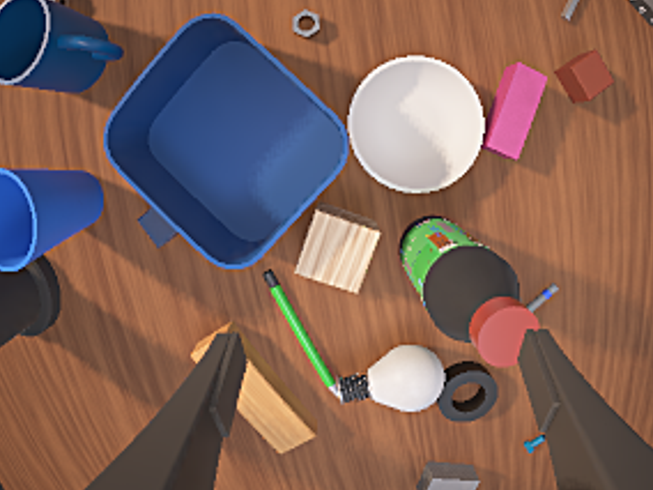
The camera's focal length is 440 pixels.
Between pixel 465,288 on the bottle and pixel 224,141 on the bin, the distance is 21.5 centimeters.
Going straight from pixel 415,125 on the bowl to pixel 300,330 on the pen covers 18.6 centimeters.
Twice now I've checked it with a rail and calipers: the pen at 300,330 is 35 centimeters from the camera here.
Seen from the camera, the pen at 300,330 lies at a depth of 35 centimeters.
